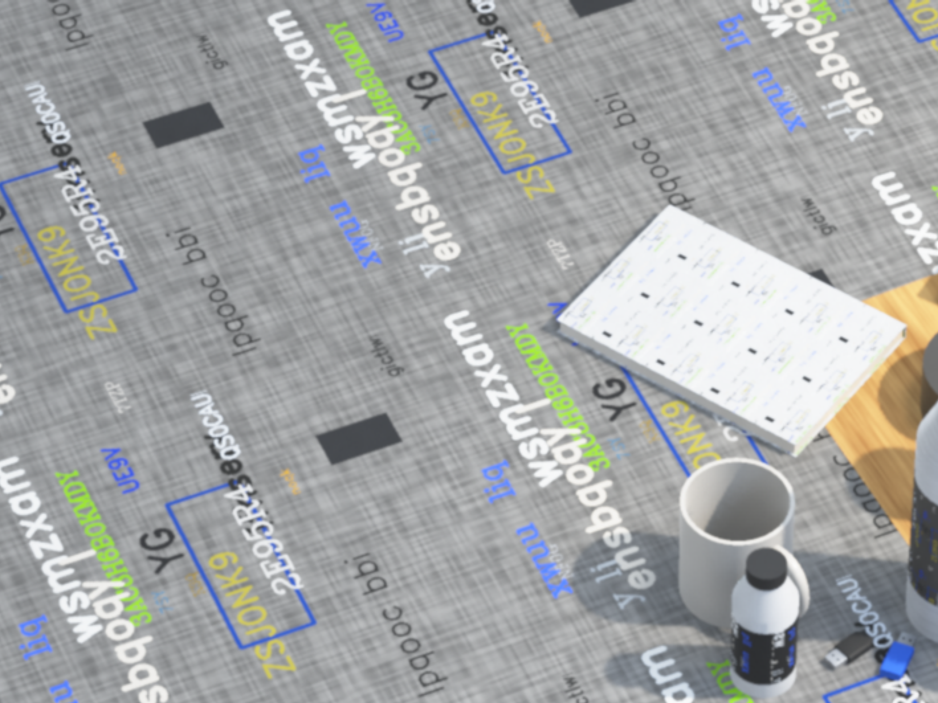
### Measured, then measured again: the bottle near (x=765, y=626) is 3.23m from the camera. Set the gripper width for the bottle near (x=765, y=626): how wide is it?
0.04m

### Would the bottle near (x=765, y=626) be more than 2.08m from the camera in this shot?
yep

